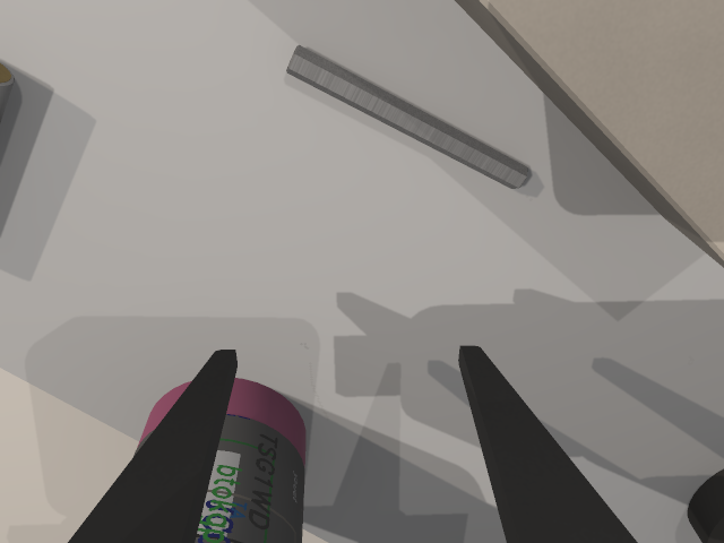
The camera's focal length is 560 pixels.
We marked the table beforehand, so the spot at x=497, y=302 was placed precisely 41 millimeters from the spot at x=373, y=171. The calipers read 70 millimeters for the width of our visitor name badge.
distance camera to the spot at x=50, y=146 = 100 millimeters.
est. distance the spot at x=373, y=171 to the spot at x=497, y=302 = 41 millimeters.
